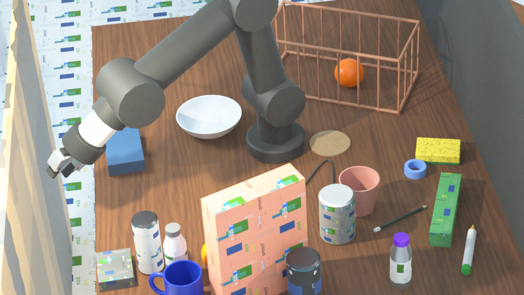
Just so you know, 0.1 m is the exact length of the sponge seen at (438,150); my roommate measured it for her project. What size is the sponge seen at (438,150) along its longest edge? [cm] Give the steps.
Actual size = 10.0 cm (from the question)
Answer: 10.0 cm
